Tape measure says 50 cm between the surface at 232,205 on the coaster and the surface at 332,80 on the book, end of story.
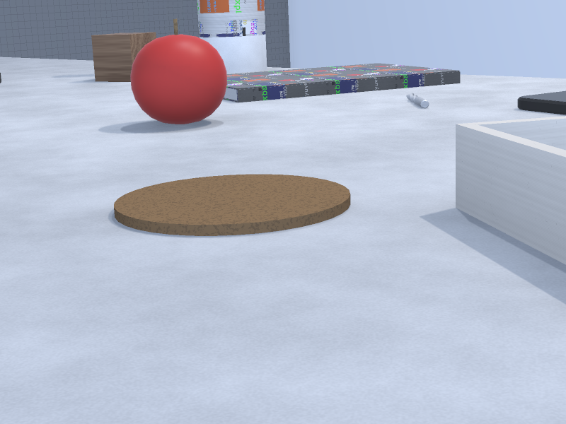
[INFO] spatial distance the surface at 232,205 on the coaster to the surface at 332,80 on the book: 50 cm
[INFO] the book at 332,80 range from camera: 87.8 cm
